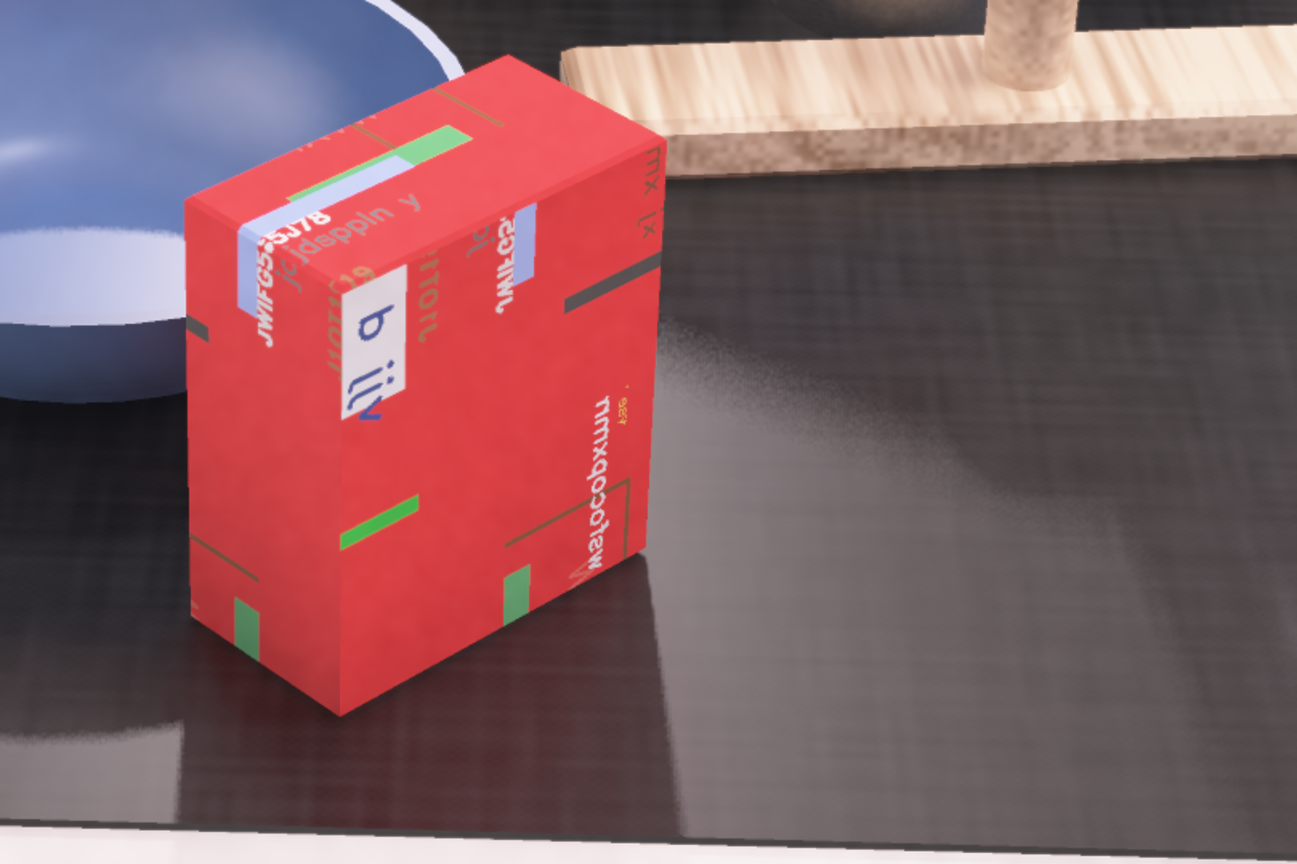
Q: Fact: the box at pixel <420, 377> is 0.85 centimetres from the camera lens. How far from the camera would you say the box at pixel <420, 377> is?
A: 0.85 centimetres can't be right. It looks like about 60.8 centimetres.
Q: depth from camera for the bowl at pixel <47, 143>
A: about 74.8 centimetres
